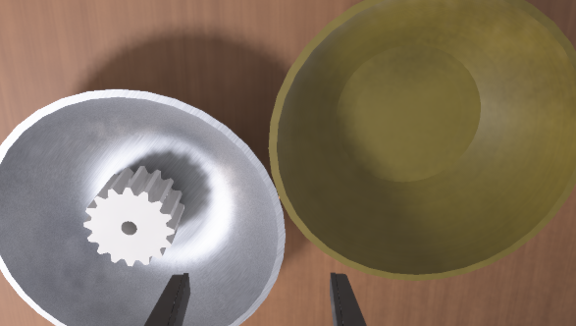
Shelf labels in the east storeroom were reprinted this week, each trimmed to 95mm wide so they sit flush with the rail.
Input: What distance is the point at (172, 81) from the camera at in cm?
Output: Measured from the camera, the point at (172, 81) is 22.3 cm away.
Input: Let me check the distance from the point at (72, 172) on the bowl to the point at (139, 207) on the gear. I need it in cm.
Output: The segment joining the point at (72, 172) on the bowl and the point at (139, 207) on the gear has a length of 4.1 cm.
